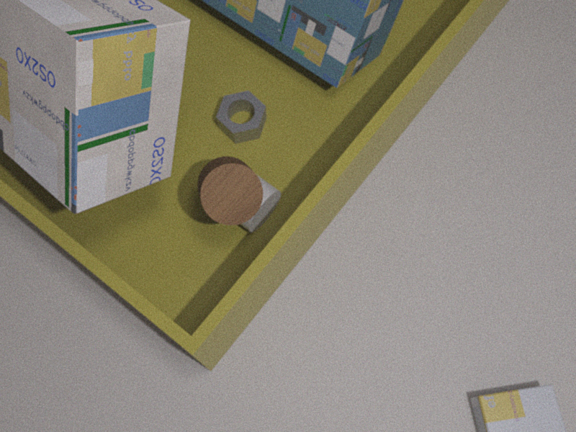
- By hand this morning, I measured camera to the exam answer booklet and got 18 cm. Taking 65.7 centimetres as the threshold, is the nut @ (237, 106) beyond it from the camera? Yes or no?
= No.
